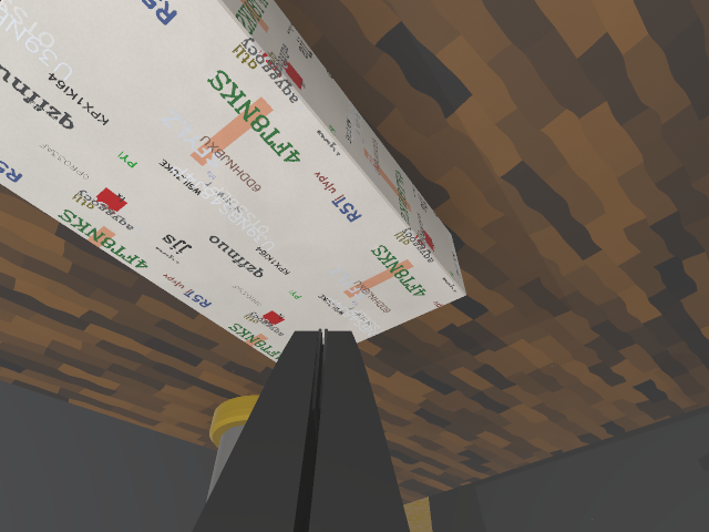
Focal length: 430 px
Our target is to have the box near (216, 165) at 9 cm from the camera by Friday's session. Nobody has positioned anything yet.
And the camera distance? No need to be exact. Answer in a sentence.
The box near (216, 165) sits about 16 cm away.
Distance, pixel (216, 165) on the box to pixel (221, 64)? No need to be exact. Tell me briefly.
Straight line: 4 cm.
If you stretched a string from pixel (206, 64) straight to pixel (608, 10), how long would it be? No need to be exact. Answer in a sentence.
The distance is about 15 cm.
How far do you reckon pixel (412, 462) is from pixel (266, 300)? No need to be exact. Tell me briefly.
Just about 33 cm.
